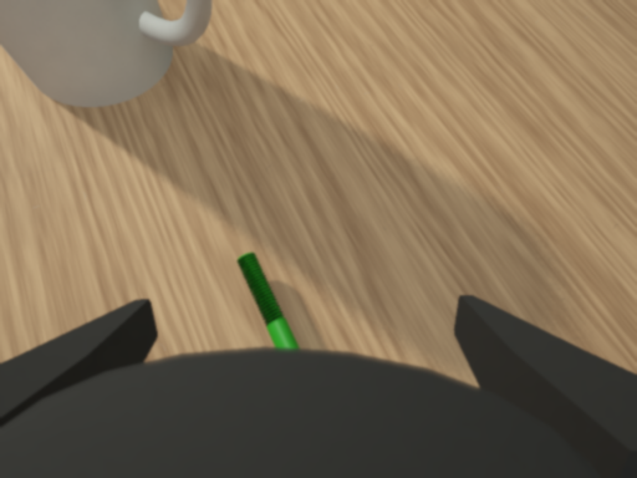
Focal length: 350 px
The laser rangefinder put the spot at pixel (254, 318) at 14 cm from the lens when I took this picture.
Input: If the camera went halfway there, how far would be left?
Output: 7 cm
